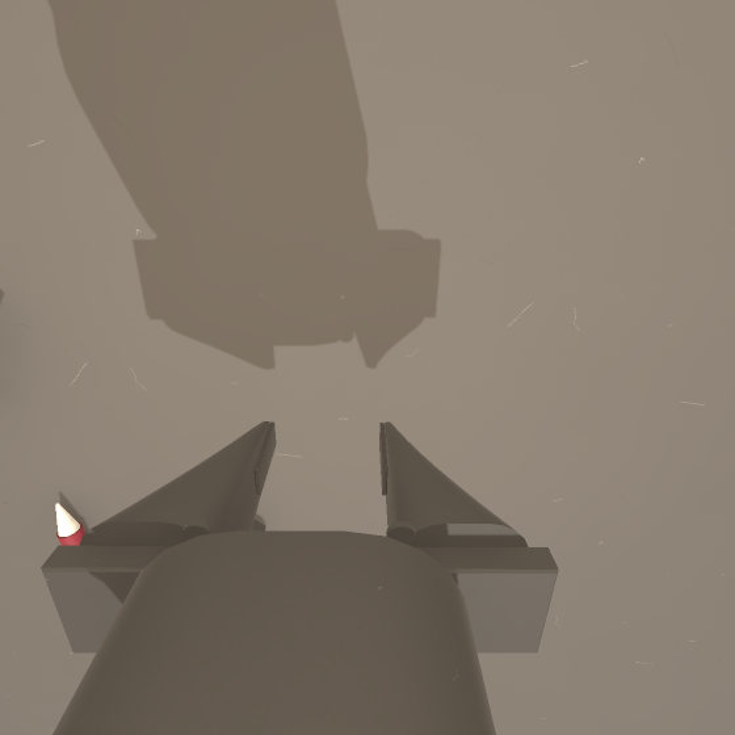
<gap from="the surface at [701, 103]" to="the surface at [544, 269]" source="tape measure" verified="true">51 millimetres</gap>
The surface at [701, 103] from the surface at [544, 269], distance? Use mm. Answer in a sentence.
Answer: That's given as 51 millimetres.
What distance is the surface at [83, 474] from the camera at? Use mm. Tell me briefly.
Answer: 148 millimetres from the camera.
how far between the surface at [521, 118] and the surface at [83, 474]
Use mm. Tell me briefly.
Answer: Straight line: 164 millimetres.
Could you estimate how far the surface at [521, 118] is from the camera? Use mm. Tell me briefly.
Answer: Depth: 110 millimetres.
